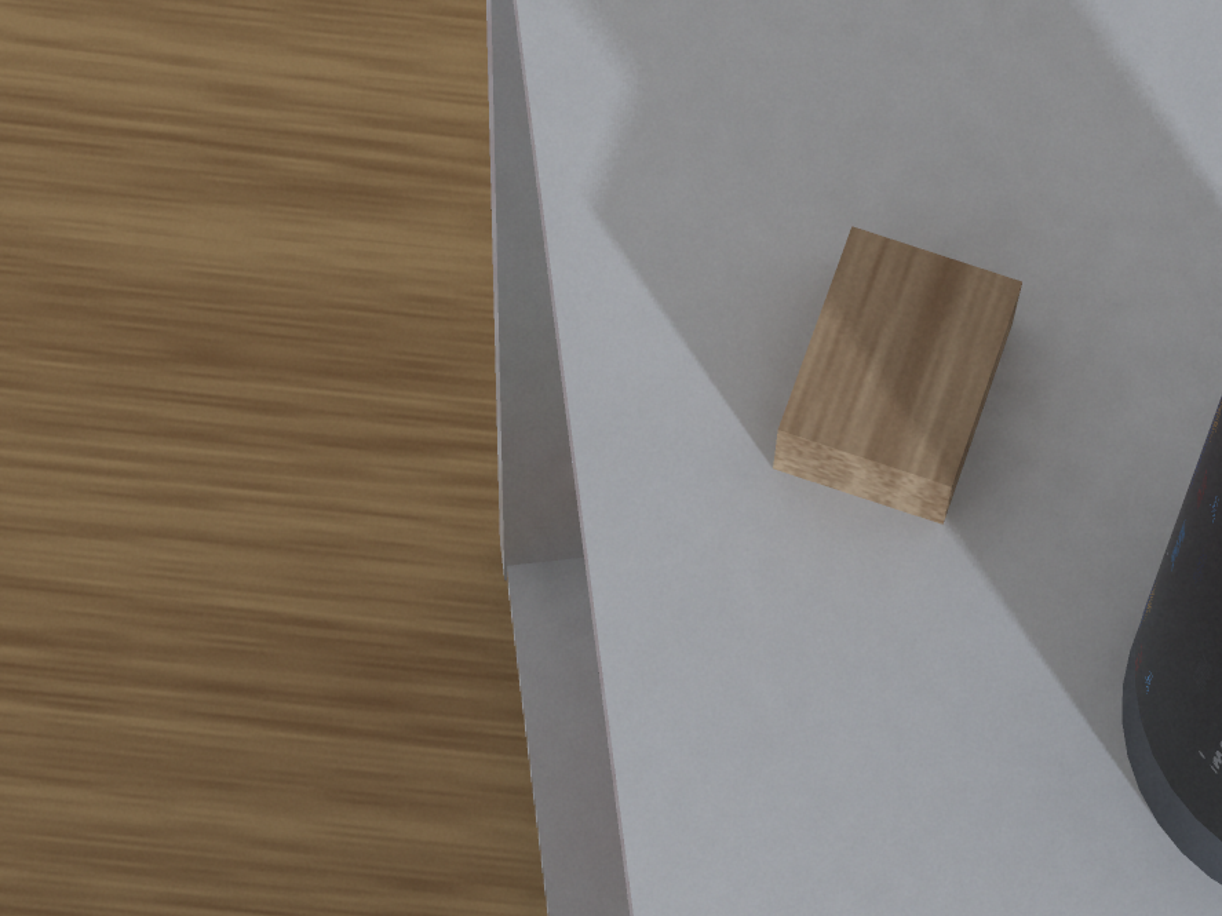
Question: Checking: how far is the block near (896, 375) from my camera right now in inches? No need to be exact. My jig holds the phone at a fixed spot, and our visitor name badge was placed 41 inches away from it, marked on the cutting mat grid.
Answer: It's roughly 24 inches from the lens.

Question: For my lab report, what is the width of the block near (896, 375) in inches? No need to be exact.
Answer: Maybe 1 inch.

